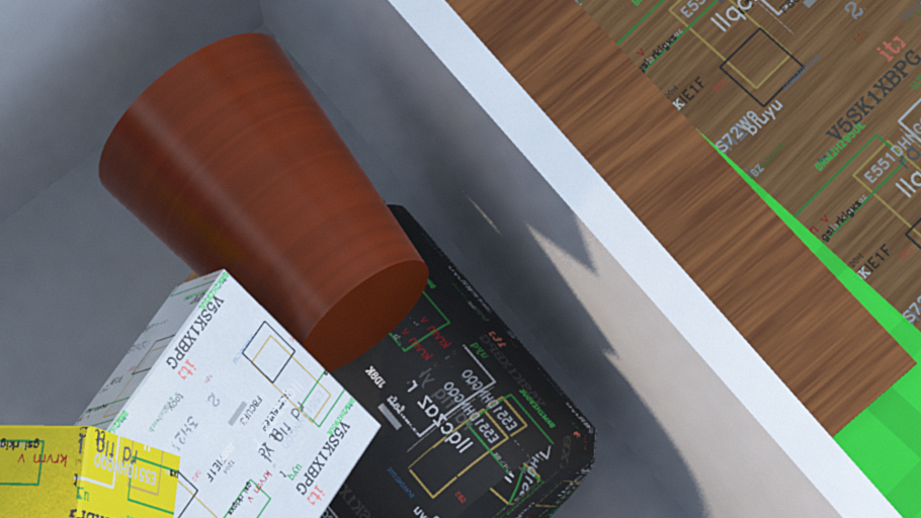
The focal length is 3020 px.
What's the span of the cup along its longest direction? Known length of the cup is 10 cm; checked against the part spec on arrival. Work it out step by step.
True size ≈ 10.0 cm, as given
No estimate is needed, so the answer is 10.0 cm.
